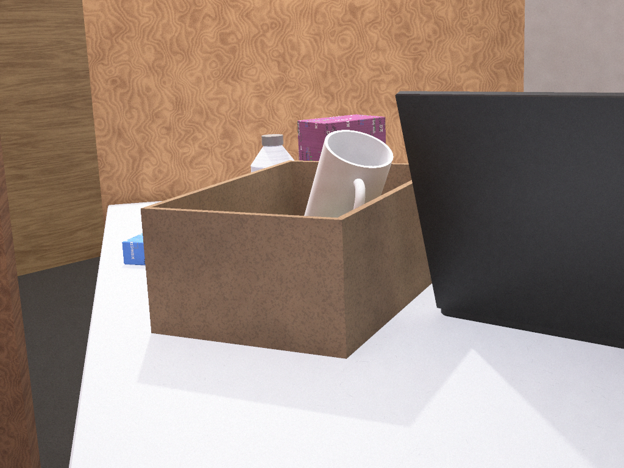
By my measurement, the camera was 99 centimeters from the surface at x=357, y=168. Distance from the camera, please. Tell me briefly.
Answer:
Depth: 99 centimeters.
